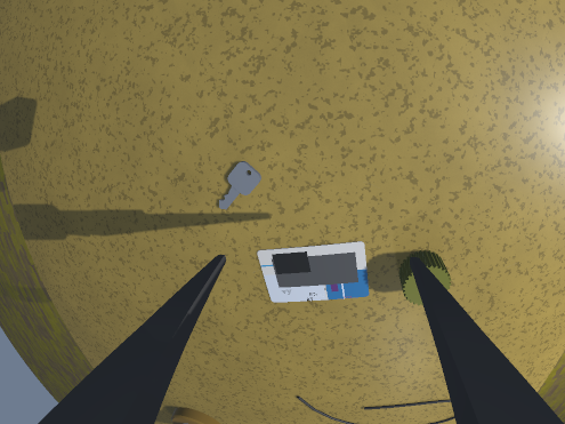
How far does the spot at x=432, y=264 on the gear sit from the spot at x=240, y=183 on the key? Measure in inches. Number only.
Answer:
6
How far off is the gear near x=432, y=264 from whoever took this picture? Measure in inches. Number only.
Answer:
7.6
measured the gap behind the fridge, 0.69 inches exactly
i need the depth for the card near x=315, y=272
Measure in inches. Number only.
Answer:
9.3
